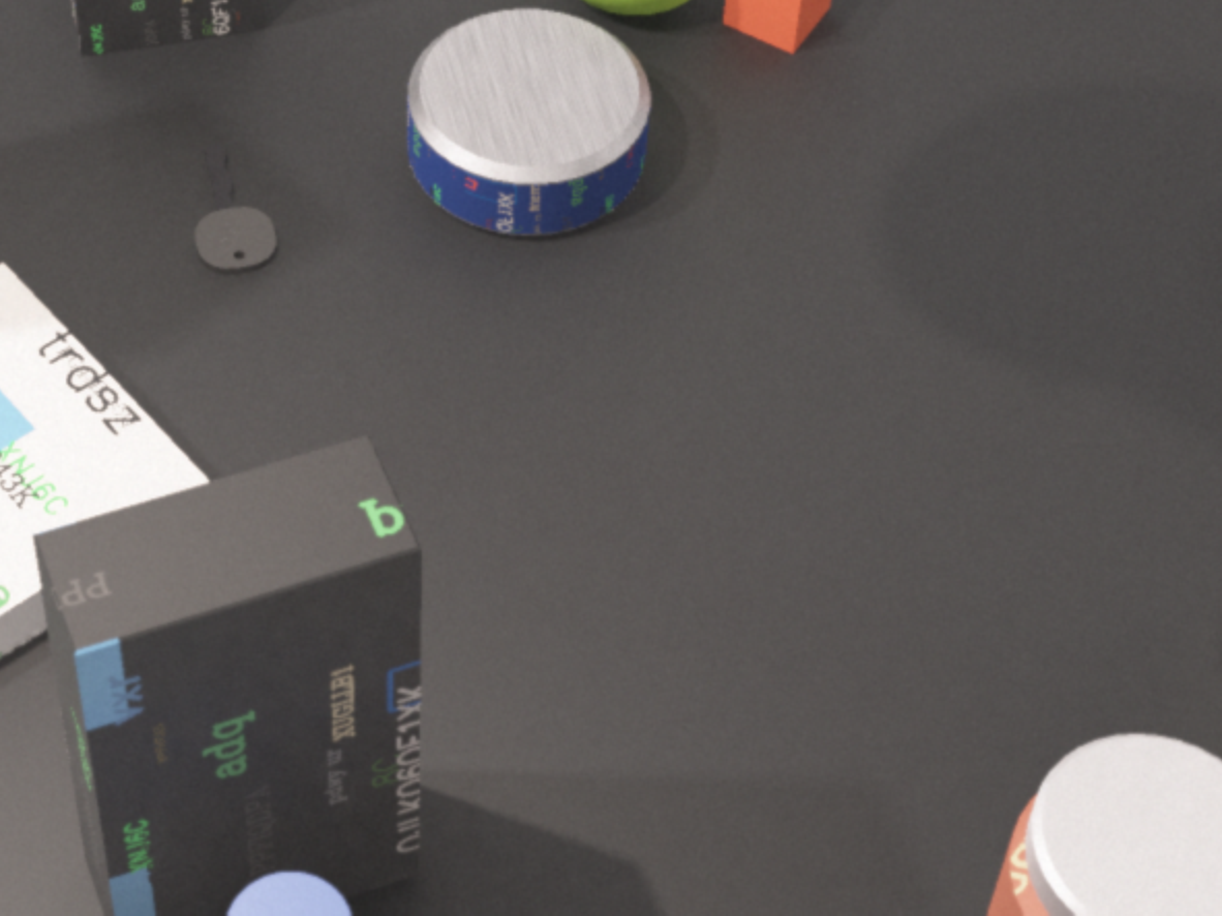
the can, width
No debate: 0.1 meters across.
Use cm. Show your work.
True size ≈ 10.0 cm (given)
No estimate is needed, so the answer is 10.0 cm.
